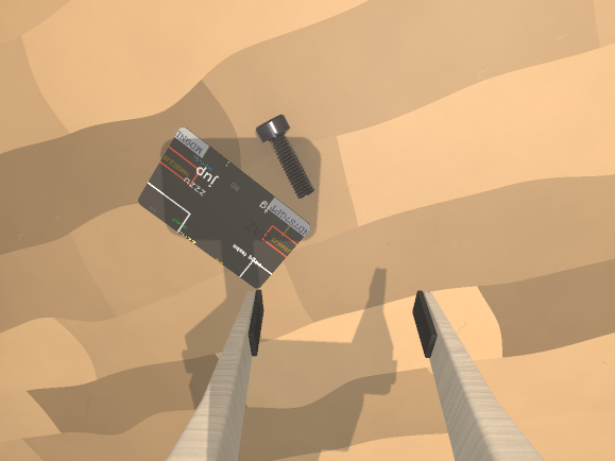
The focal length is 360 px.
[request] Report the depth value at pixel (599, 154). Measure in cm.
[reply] 16.8
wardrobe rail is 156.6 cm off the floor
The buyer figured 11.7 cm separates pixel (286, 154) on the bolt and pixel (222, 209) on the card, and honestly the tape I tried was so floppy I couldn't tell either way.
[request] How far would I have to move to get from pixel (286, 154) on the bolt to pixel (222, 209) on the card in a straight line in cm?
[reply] 5.2
